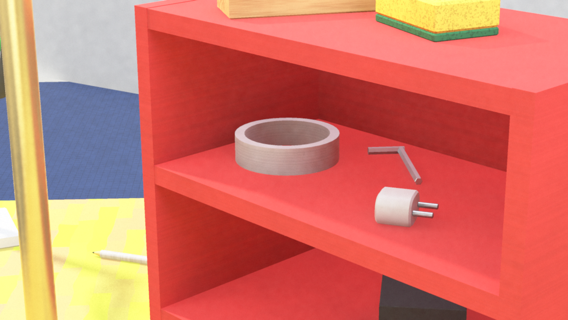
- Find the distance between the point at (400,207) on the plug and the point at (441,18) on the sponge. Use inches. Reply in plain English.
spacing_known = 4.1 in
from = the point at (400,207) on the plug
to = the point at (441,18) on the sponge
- The 3D distance between the point at (400,207) on the plug and the point at (441,18) on the sponge comes to 4.1 in.
